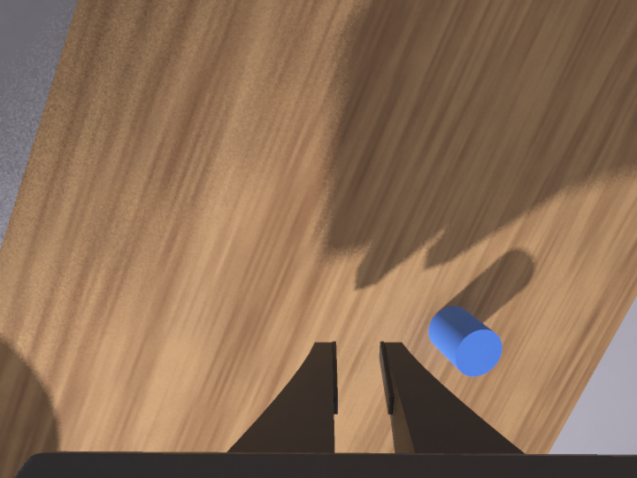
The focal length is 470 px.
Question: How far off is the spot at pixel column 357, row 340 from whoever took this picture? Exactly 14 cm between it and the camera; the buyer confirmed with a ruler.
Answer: 14 cm

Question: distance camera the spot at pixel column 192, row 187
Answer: 11.7 cm

